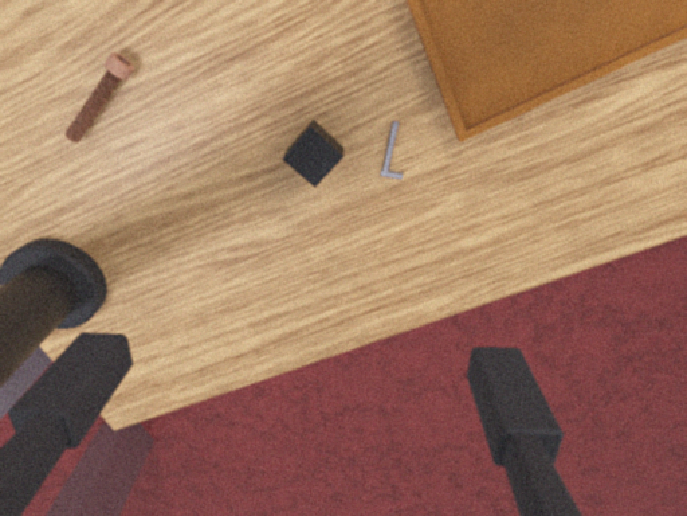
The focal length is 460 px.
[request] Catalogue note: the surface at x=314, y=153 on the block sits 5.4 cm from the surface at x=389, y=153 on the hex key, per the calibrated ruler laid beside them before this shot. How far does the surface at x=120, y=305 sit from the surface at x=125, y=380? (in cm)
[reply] 7.8
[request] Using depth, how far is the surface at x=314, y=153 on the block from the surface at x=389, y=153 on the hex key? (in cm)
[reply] 5.4
